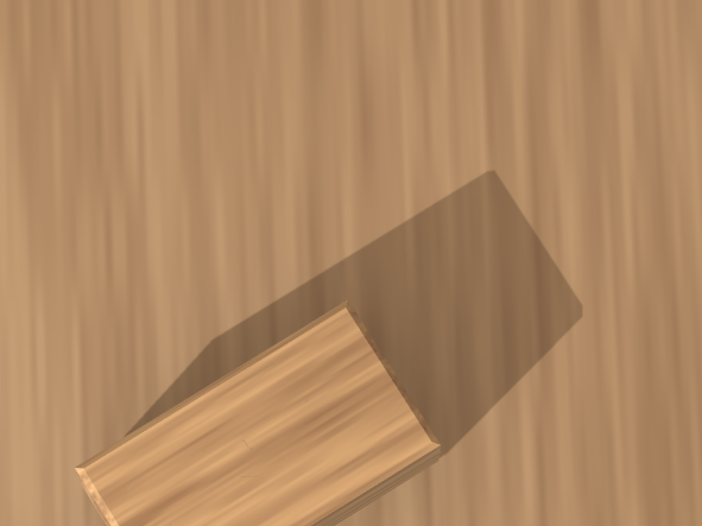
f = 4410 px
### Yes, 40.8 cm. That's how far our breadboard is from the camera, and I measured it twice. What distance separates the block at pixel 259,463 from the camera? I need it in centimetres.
92.9 cm.

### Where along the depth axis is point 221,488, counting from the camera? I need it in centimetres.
92.7 cm.

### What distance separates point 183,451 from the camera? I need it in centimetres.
92.9 cm.

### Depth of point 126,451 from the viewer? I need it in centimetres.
92.9 cm.

